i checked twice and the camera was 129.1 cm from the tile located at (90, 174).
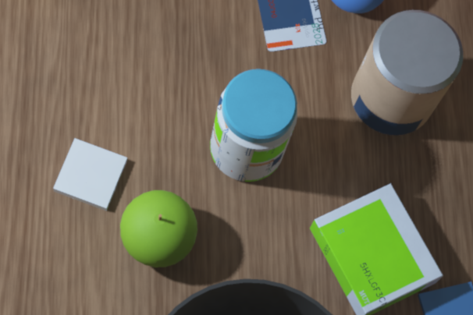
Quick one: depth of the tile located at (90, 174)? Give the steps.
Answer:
Depth = 129.1 cm, as given
So the depth is 129.1 cm.
